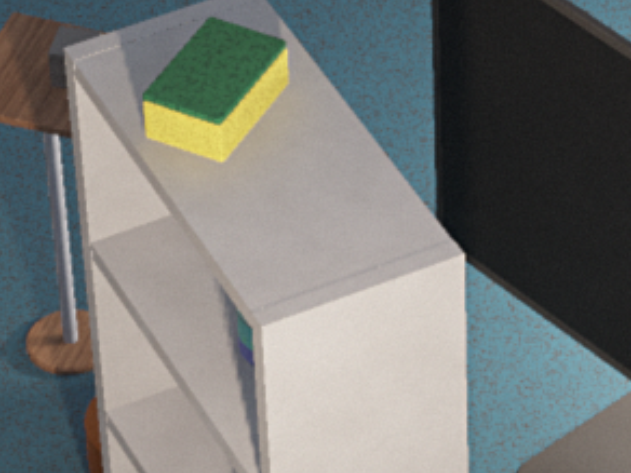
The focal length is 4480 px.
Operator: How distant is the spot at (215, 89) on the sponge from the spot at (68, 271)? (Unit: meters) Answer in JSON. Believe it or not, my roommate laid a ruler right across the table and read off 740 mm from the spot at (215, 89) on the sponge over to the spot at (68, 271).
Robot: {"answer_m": 0.74}
